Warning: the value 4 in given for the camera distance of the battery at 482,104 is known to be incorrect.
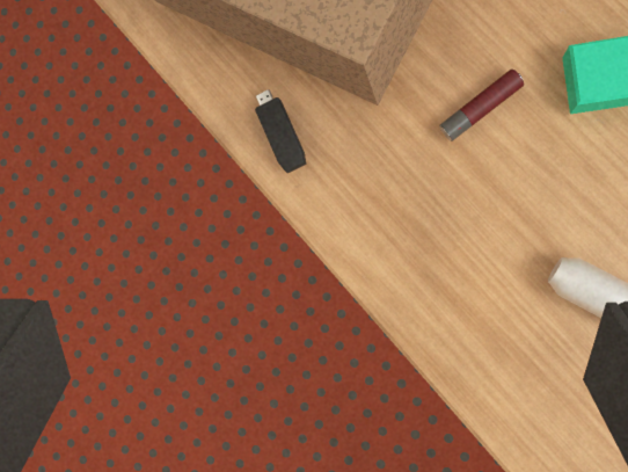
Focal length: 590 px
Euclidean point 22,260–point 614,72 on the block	50 in
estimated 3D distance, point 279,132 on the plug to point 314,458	37 in
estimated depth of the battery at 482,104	11 in
